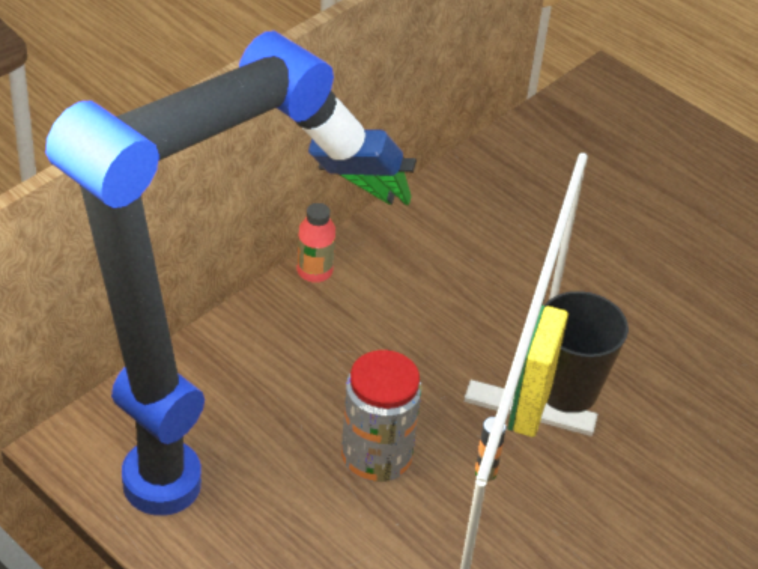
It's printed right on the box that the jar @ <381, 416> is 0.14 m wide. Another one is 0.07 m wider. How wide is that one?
0.21 m.
